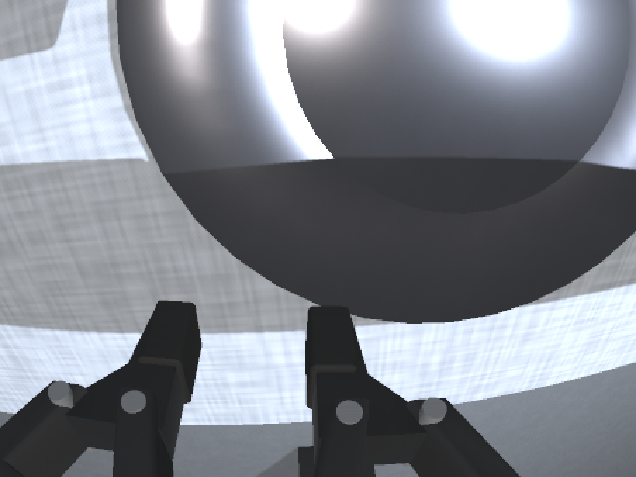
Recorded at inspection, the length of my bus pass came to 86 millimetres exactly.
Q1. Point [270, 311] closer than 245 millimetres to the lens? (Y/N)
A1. Y

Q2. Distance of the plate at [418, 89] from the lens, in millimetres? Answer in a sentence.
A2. The distance between the lens and the plate at [418, 89] is 150 millimetres.

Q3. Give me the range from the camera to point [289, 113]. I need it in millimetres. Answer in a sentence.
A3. Point [289, 113] sits 151 millimetres from the camera.

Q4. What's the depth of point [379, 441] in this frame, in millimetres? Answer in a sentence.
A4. The camera sees point [379, 441] at a depth of 68 millimetres.

